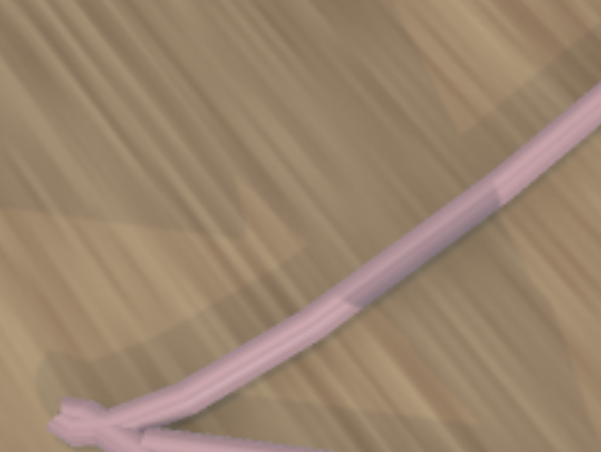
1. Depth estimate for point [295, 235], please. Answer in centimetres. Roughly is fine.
17 cm
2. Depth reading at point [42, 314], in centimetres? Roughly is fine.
17 cm
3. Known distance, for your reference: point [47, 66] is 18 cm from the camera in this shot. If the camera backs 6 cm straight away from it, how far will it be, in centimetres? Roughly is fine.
24 cm
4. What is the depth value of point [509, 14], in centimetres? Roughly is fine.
17 cm
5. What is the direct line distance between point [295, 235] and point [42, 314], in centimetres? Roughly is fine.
3 cm
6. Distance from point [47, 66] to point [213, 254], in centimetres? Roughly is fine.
4 cm
